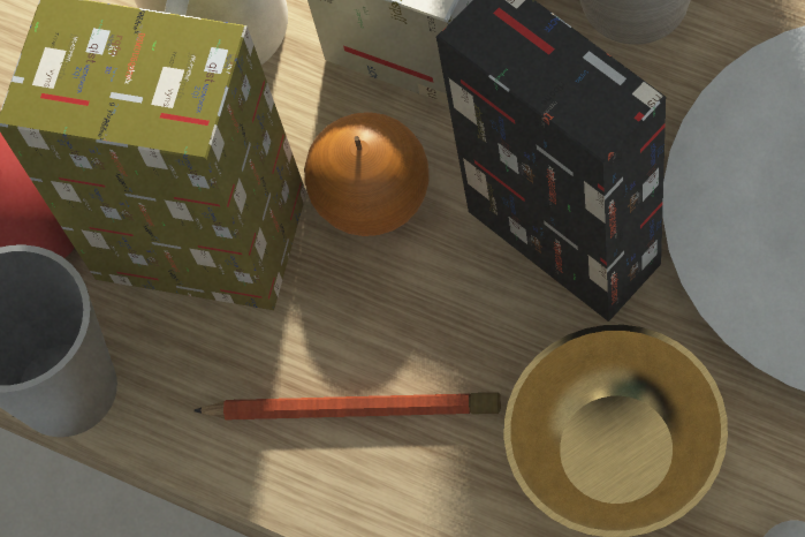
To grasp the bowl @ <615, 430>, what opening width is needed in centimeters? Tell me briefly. Approximately 10.1 centimeters.
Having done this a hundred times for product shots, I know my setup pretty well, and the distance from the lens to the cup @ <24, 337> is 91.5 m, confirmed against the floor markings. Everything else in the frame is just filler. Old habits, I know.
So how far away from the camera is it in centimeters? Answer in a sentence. About 91.5 centimeters, going by the photo. Is 91.5 m a typo?
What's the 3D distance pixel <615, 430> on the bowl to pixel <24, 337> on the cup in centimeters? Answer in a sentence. I get 28 centimeters.
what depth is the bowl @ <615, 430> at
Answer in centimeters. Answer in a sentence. The camera is 91.4 centimeters from the bowl @ <615, 430>.
